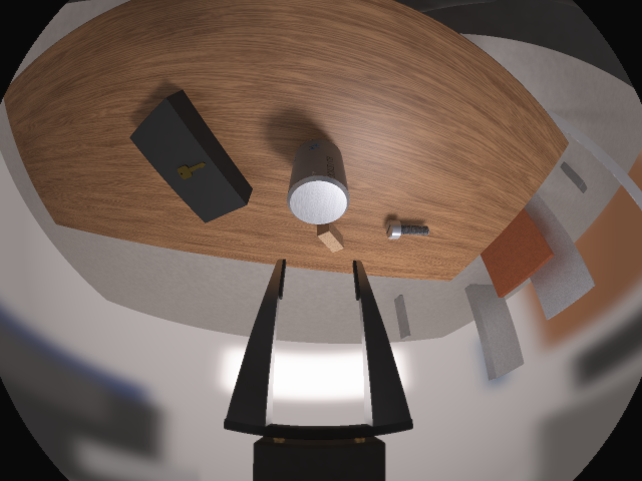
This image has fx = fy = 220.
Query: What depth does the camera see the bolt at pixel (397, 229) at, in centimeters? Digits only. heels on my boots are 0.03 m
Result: 39.7
